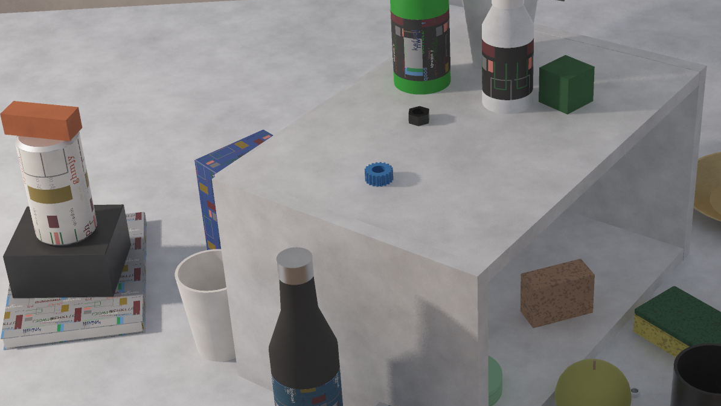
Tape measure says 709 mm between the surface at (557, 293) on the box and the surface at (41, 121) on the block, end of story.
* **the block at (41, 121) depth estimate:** 1760 mm
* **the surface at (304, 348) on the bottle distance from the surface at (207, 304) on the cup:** 275 mm
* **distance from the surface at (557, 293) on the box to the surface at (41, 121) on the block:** 709 mm
